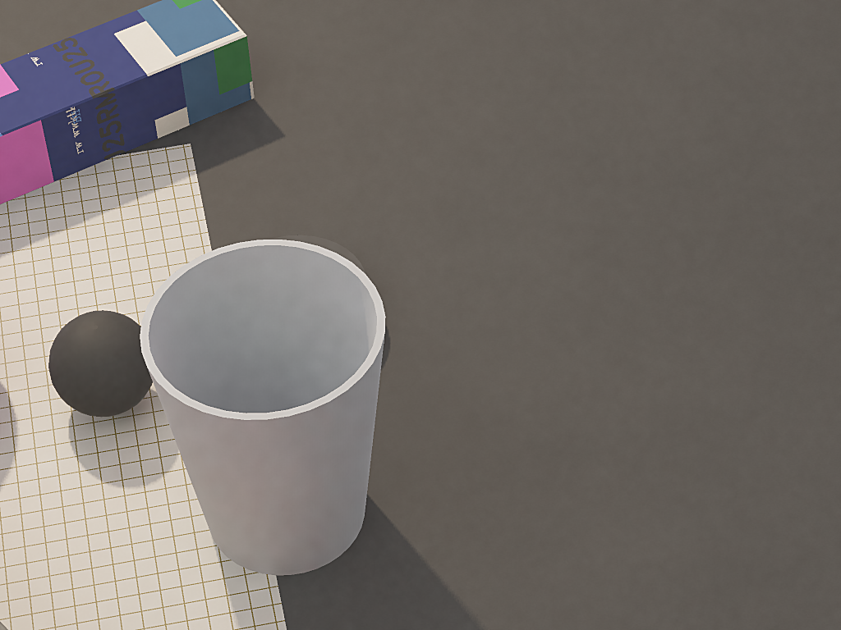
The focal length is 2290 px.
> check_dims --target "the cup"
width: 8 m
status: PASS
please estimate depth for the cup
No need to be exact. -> 88 centimetres
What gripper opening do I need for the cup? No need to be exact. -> About 8 centimetres, going by the photo. Is 8 m a typo?
